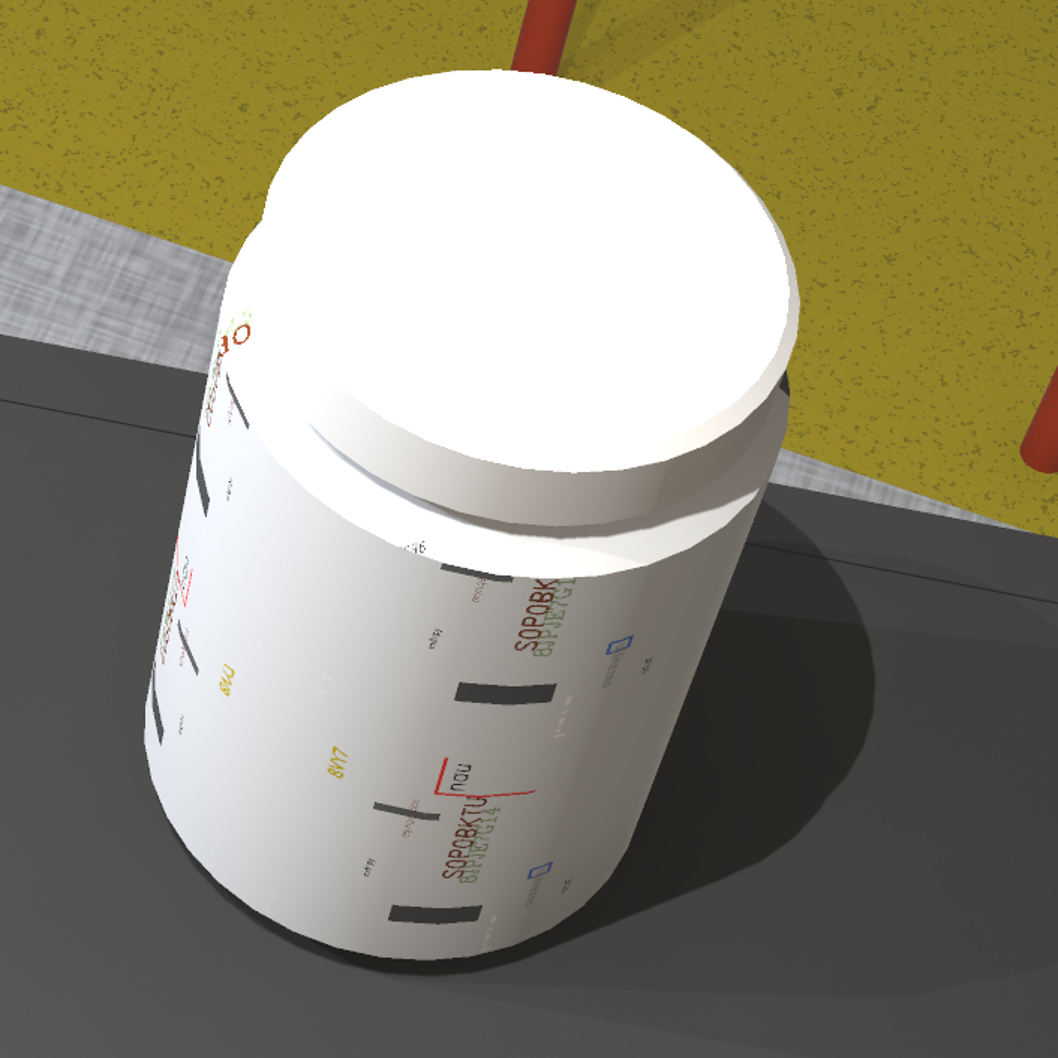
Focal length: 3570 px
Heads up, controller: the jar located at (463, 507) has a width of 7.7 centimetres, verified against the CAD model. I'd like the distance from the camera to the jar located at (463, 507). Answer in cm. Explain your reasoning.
True span ≈ 7.7 cm (given)
Endpoints: (201, 417), (717, 611)
Span in the image = sqrt((717 - 201)^2 + (611 - 417)^2) = 551 px
Distance from the camera = focal length * true span / span in the image = 3570 * 7.7 / 551 = 49.9 cm
